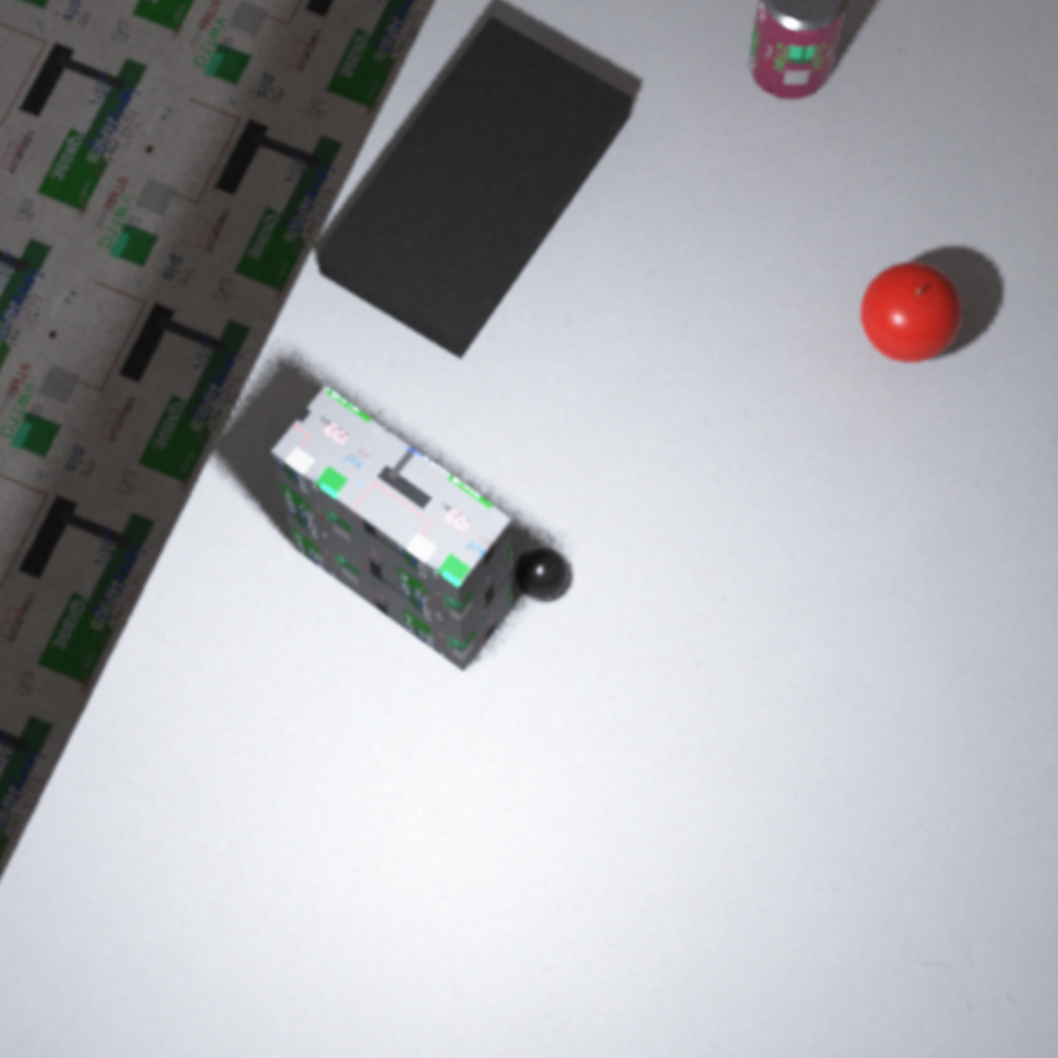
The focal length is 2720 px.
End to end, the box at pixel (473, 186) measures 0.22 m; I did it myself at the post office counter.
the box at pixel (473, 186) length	0.22 m
